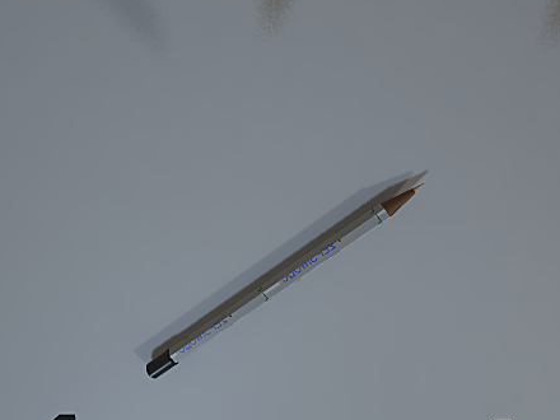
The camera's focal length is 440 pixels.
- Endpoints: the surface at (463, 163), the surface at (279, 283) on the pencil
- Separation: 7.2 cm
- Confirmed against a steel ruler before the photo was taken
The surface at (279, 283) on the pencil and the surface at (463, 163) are 7.2 cm apart.
